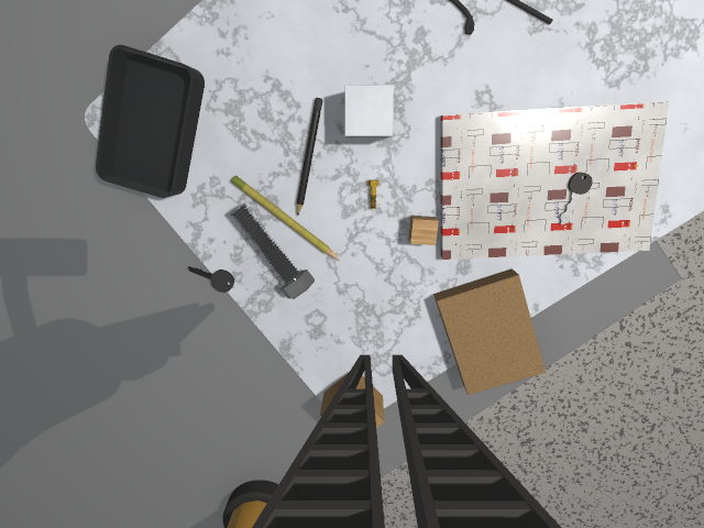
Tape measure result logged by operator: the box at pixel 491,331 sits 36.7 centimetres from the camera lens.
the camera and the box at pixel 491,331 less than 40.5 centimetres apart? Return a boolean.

true

